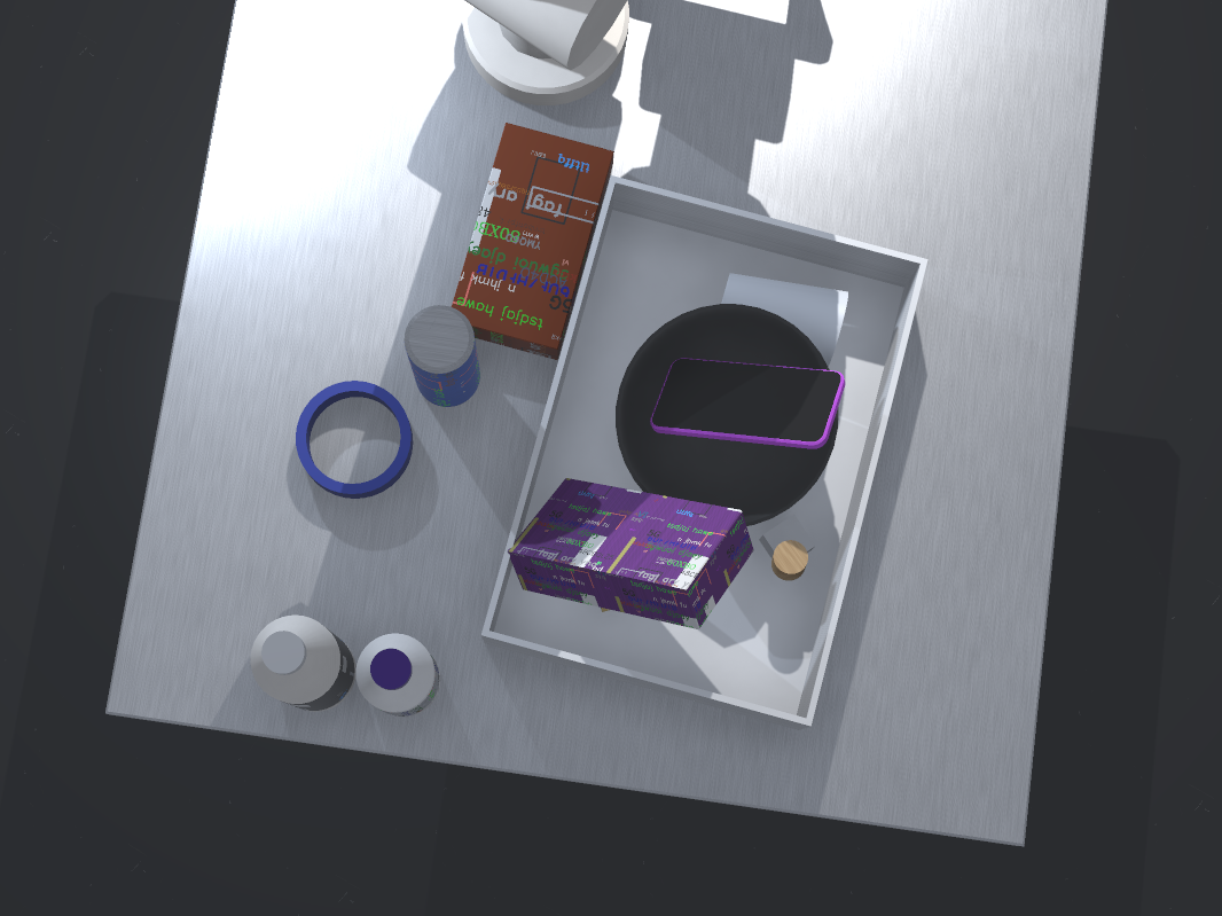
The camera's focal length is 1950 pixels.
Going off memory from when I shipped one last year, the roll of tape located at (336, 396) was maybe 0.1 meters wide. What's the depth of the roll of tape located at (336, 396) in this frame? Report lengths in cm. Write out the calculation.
Actual size ≈ 9.6 cm
Endpoints: (312, 397), (396, 481)
Size in pixels = √((396 - 312)² + (481 - 397)²) = 119 px
Depth = focal length · actual size / size in pixels = 1950 · 9.6 / 119 = 157.3 cm
